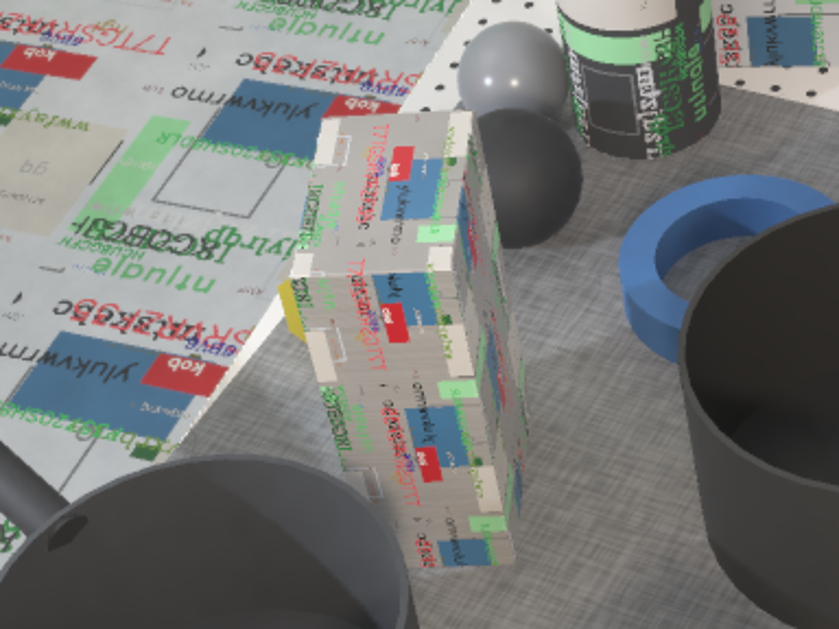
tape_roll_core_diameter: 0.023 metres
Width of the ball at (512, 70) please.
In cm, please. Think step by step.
Depth ≈ 121.8 cm
Edge pixels: (457, 68), (564, 71)
Apparent size = √((564 - 457)² + (71 - 68)²) = 107 px
Focal length ≈ 2470 px
True size = depth × apparent size / focal length = 121.8 × 107 / 2470 = 5.3 cm
